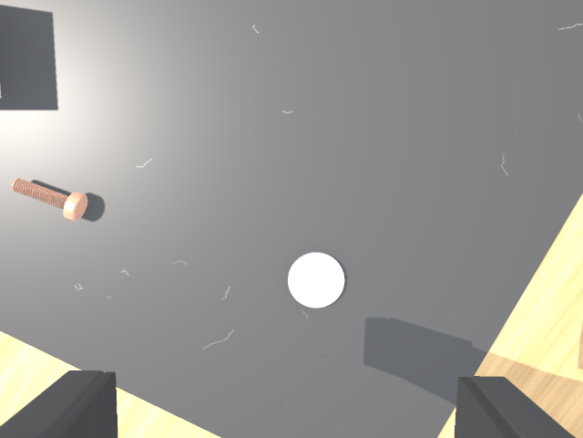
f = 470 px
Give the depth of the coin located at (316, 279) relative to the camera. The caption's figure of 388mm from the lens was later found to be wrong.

195mm.

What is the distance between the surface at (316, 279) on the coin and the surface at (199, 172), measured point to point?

66mm.

